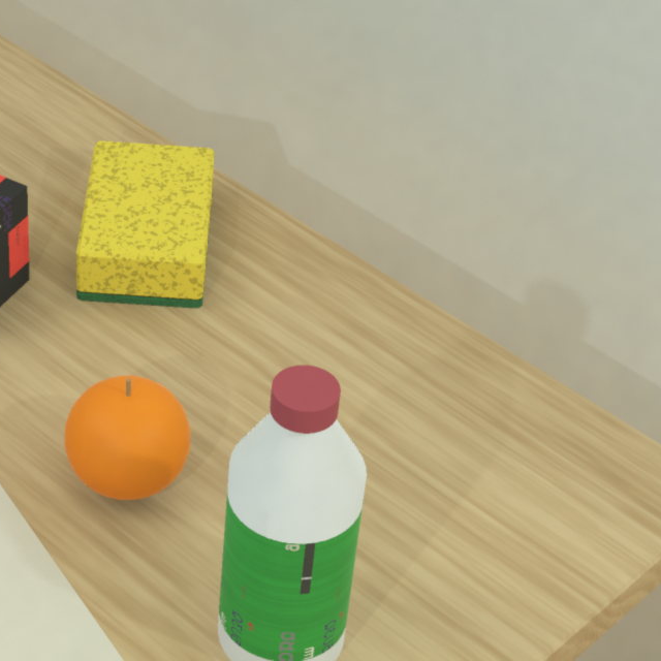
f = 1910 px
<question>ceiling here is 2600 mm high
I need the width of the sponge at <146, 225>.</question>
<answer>Maybe 74 mm.</answer>
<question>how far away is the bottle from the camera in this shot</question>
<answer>It's about 841 mm away.</answer>
